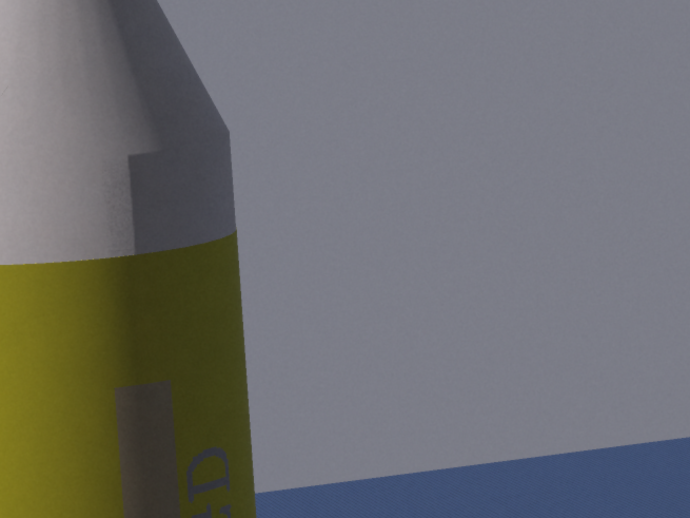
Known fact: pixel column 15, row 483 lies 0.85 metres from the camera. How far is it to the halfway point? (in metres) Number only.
0.425
